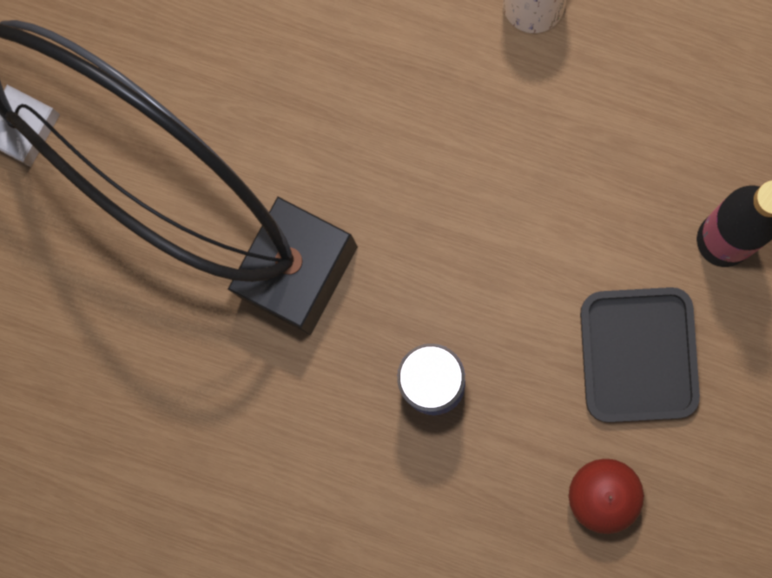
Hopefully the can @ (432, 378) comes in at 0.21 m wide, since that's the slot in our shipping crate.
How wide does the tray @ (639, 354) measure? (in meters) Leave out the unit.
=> 0.12
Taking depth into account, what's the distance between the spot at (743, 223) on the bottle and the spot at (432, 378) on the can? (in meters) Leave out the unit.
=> 0.33
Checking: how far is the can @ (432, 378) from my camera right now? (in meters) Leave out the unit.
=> 1.28
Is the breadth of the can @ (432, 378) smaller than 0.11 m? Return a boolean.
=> True
